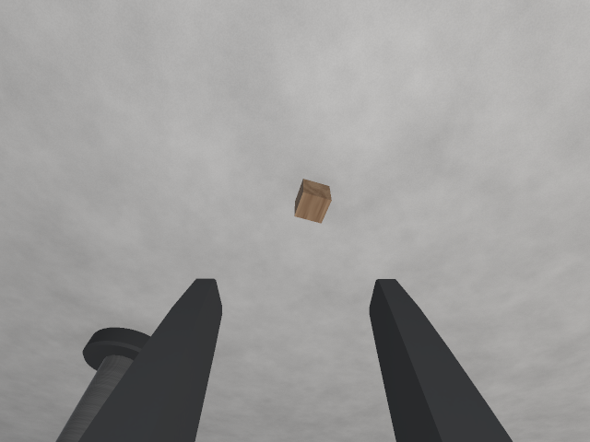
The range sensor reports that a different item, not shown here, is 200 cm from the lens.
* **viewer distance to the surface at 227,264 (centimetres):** 26.1
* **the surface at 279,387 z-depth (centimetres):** 40.2
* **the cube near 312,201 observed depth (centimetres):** 19.4
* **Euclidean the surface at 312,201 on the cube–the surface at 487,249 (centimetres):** 16.7
